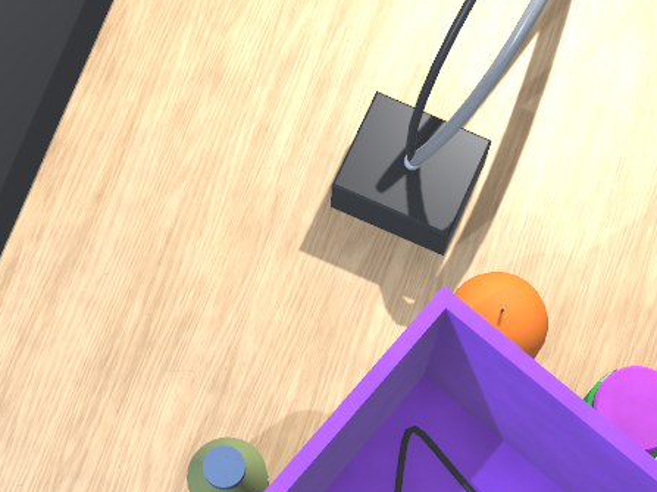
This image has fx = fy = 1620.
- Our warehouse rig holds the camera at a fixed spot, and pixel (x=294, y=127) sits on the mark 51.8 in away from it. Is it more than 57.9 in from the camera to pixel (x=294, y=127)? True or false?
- False.
